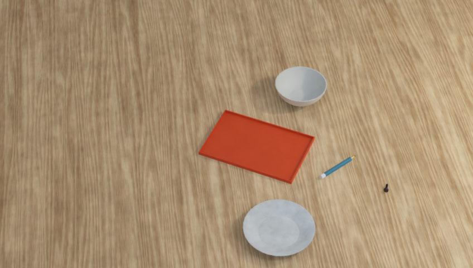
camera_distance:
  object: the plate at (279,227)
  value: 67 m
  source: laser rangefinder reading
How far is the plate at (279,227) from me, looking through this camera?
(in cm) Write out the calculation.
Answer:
67 m can't be right, so I'll go by the picture.
True size ~ 20.0 cm
Endpoints: (243, 227), (314, 227)
Size in pixels = 314 - 243 = 71 px
Focal length ~ 940 px
Distance = focal length * true size / size in pixels = 940 * 20.0 / 71 = 264.8 cm
